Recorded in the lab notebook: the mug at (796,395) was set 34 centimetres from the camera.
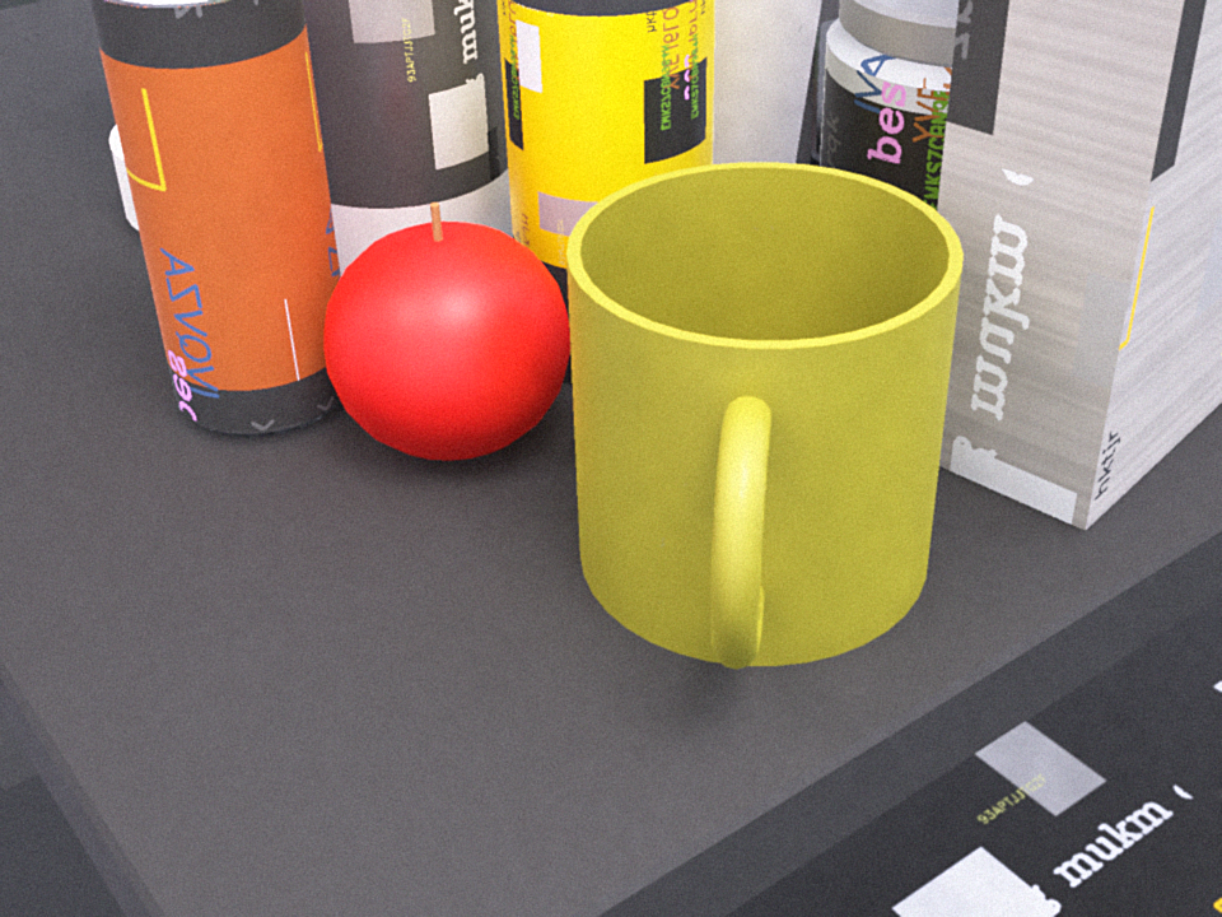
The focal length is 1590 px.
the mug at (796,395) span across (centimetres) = 8.7
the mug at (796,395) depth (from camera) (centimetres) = 34
